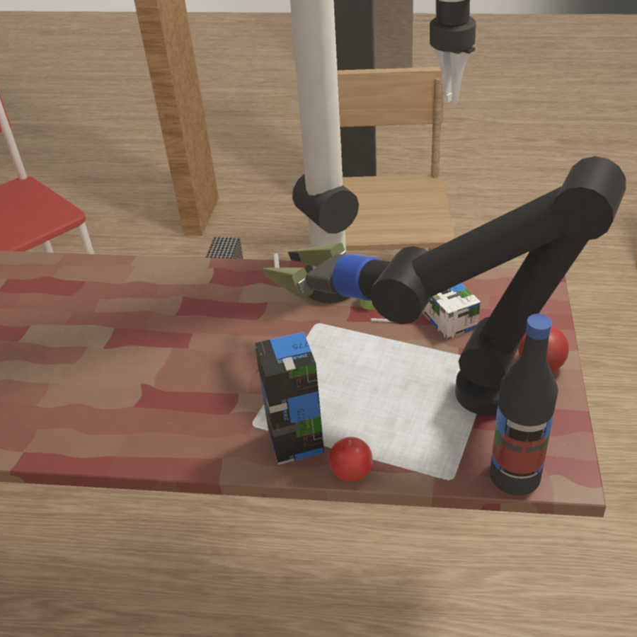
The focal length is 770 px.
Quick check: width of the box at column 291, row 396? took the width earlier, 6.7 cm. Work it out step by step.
True size ≈ 6.7 cm (as stated)
Answer: 6.7 cm
